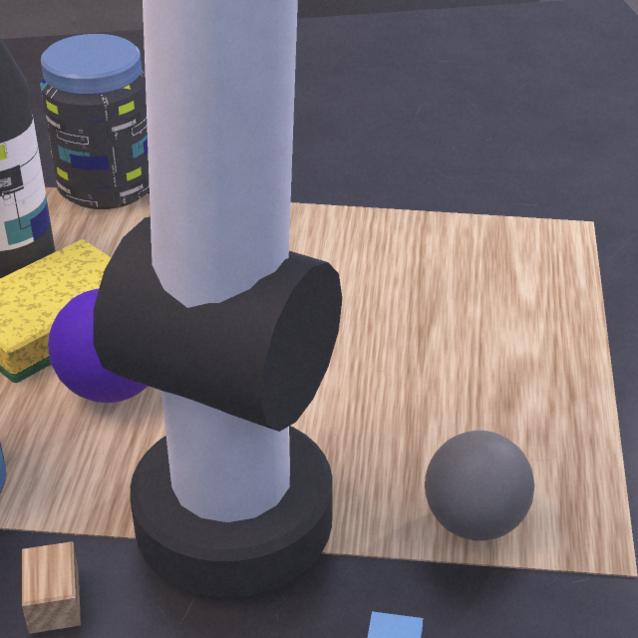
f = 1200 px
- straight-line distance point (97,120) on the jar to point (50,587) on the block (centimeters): 36.1
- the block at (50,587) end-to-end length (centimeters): 4
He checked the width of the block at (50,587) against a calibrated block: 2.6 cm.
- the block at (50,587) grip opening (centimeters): 2.6
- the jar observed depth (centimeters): 81.1
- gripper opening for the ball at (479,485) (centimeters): 5.4
